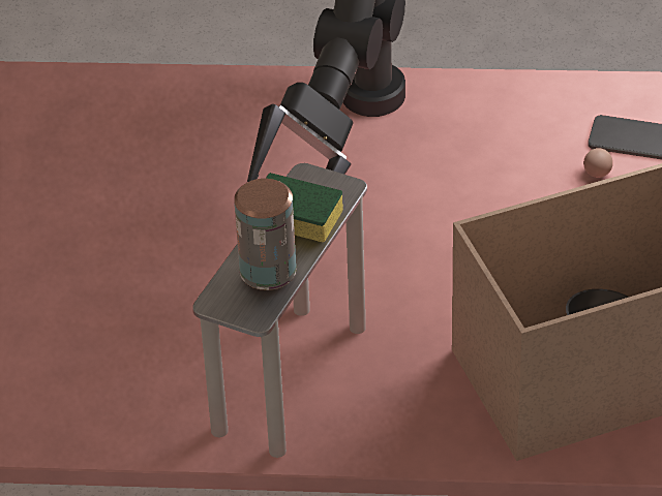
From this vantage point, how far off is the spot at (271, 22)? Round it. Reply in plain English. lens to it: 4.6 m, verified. The answer is 4.6 m.
